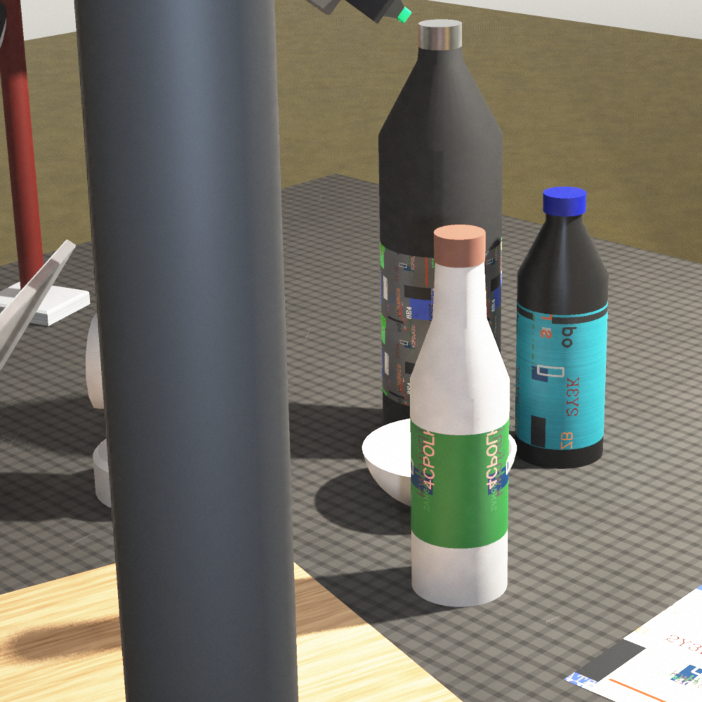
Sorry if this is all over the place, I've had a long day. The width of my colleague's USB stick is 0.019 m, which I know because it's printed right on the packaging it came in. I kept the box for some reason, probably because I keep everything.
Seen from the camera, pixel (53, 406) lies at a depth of 1.383 m.
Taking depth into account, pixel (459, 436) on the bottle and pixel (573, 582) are 0.139 m apart.
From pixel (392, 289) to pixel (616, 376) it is 0.262 m.
